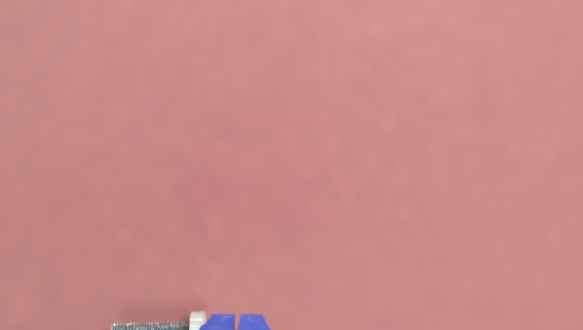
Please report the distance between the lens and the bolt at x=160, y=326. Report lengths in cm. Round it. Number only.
13
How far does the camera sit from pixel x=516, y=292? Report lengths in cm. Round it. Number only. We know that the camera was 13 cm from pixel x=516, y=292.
13
